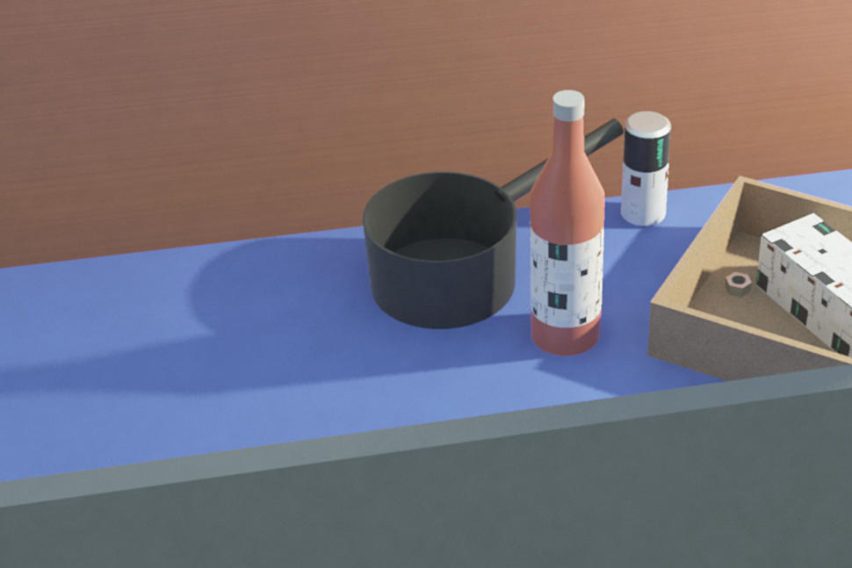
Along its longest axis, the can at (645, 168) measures 14 centimeters.
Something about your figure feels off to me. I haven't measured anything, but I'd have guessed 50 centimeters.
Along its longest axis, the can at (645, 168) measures 14 centimeters.
